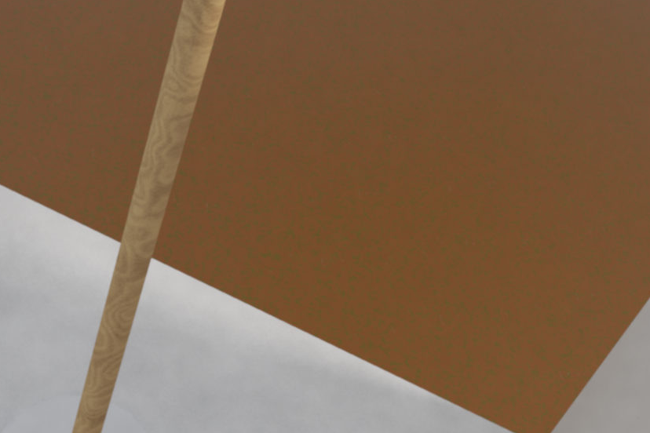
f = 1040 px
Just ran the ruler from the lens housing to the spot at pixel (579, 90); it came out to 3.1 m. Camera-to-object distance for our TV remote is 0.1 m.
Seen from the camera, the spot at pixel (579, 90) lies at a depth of 3.1 m.
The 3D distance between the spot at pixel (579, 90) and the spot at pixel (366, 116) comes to 0.8 m.
